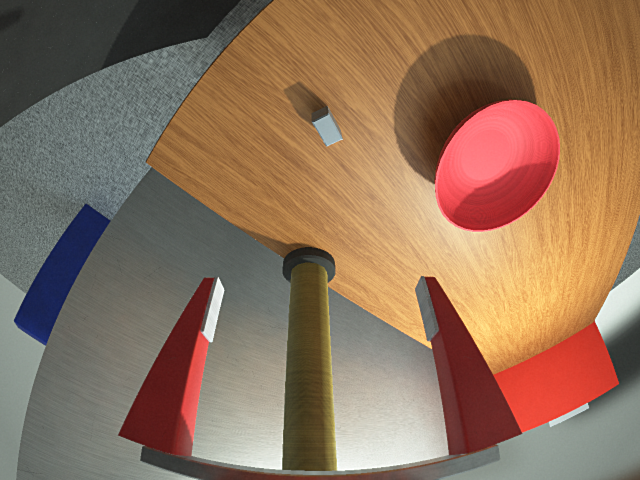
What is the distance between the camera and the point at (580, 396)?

Approximately 82.7 centimetres.

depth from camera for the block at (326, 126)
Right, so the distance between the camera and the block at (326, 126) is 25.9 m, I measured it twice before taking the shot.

I think there's been a mix-up: it looks like 25.9 centimetres, not 25.9 m.

